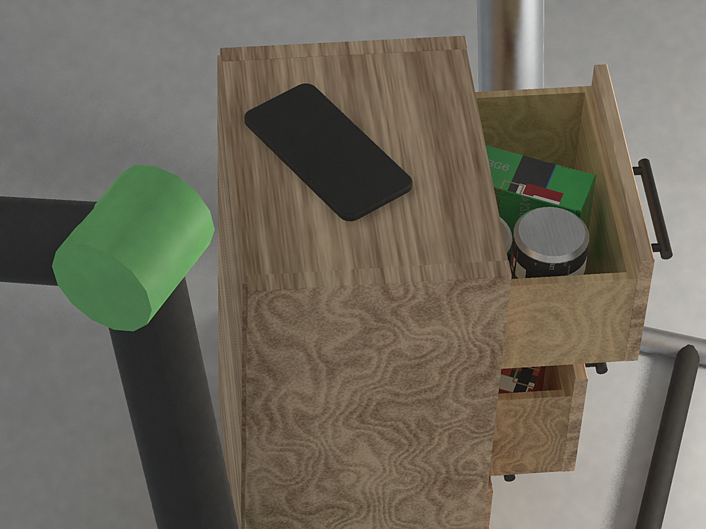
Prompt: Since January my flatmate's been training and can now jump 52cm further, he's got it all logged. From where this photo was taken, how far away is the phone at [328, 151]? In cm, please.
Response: 244cm

